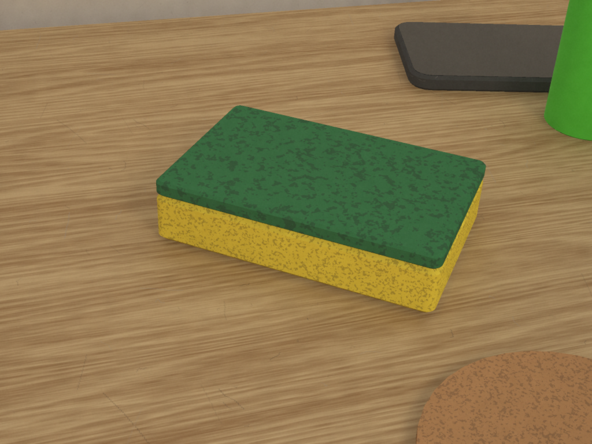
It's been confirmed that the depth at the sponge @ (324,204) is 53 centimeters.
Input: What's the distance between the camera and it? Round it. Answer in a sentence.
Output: In camera coordinates, the sponge @ (324,204) has a depth of 53 centimeters.
